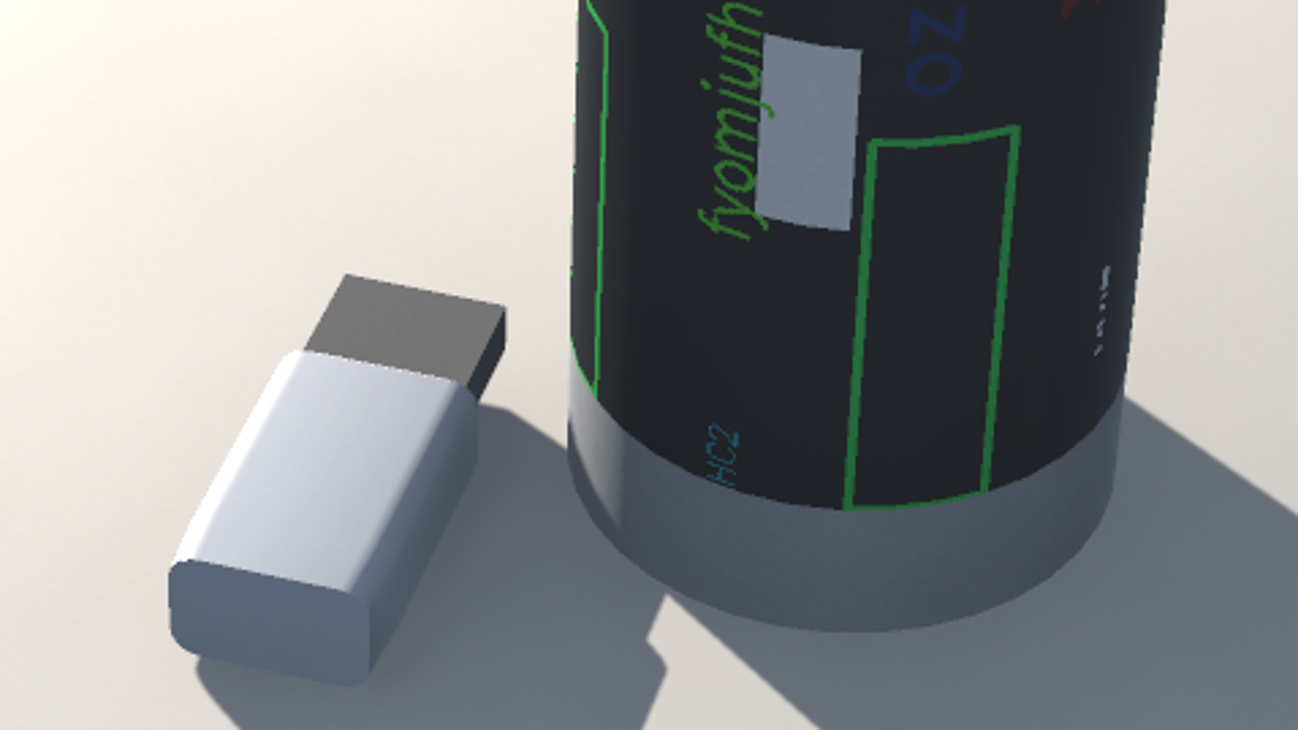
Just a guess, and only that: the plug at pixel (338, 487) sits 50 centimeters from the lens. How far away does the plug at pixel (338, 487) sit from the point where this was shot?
about 46.5 centimeters
